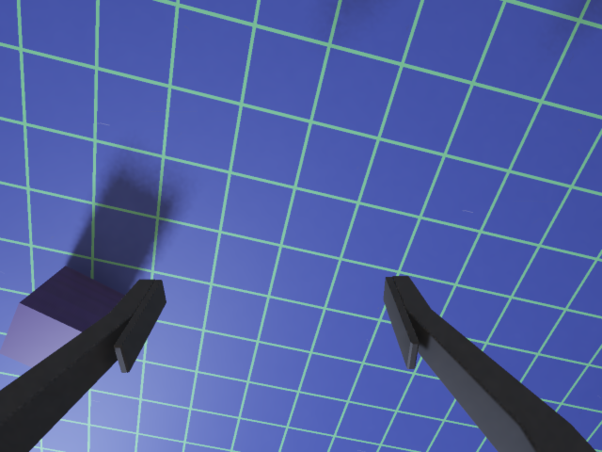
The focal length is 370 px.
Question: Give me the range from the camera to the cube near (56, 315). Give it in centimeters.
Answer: 16.9 centimeters.

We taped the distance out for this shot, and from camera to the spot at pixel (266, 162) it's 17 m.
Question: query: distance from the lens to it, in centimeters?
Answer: About 17.2 centimeters, going by the photo. Is 17 m a typo?

